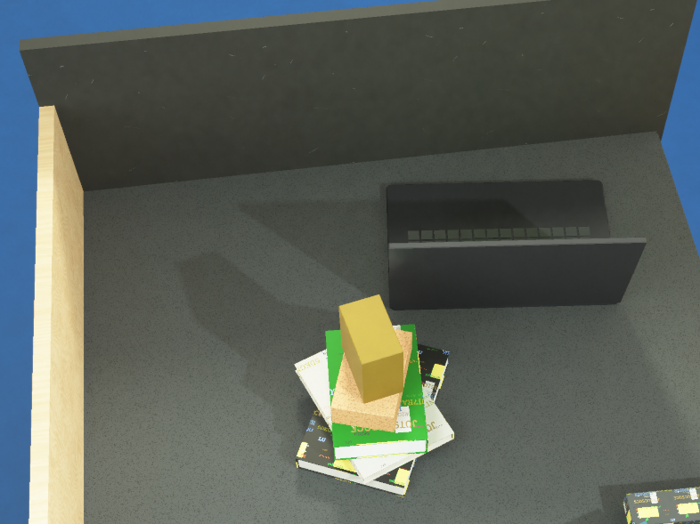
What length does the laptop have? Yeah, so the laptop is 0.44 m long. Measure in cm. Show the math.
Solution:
Physical size ≈ 44.0 cm, as given
Answer: 44.0 cm
